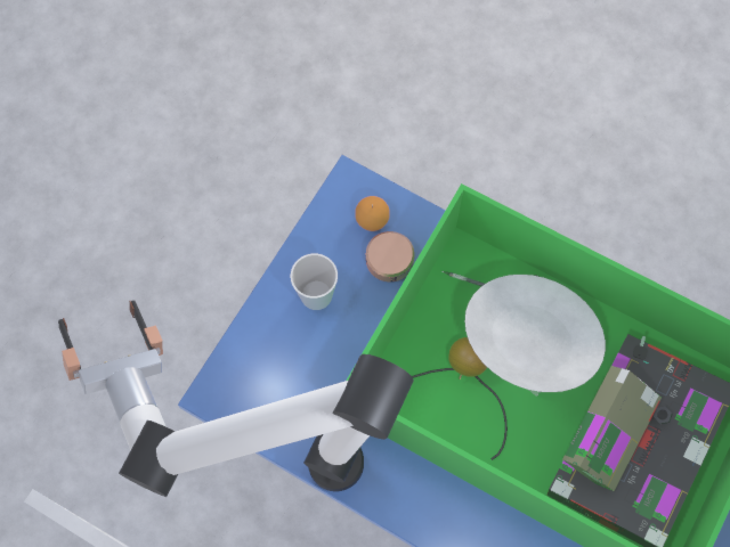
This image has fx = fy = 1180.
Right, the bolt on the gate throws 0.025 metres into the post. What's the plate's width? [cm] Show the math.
Distance ~ 189.8 cm
Endpoints: (470, 300), (599, 365)
Apparent size = sqrt((599 - 470)**2 + (365 - 300)**2) = 144 px
Real size = distance * apparent size / focal length = 189.8 * 144 / 1180 = 23.2 cm
